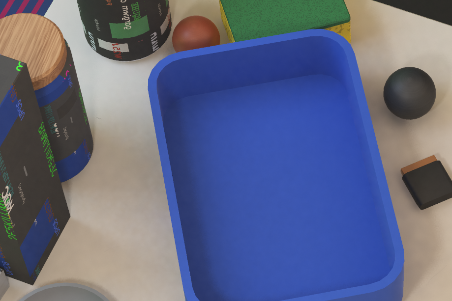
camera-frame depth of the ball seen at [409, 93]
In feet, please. 4.7 ft
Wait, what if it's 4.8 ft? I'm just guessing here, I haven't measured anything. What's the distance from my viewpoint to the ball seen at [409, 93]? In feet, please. 4.7 ft
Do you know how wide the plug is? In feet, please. 0.1 ft
